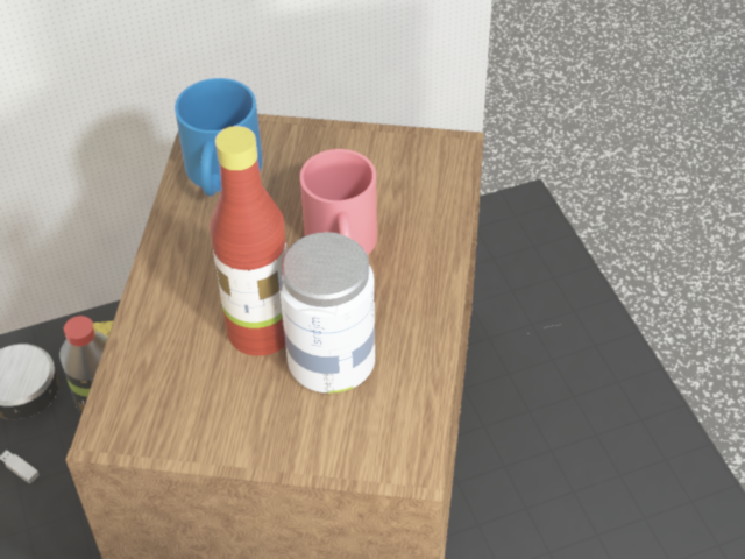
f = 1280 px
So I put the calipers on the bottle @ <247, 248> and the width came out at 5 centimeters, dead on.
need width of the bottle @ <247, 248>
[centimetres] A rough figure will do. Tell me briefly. 5 centimeters
